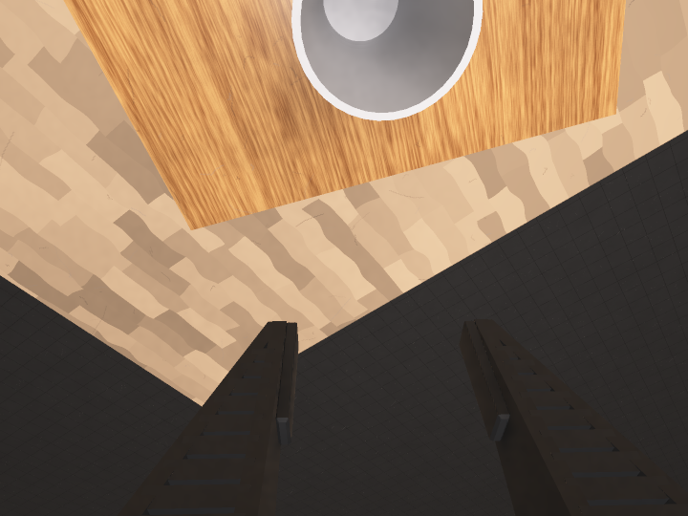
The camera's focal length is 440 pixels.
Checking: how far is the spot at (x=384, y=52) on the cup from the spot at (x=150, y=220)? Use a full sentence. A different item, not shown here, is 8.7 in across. The spot at (x=384, y=52) on the cup and the spot at (x=150, y=220) are 7.6 in apart.
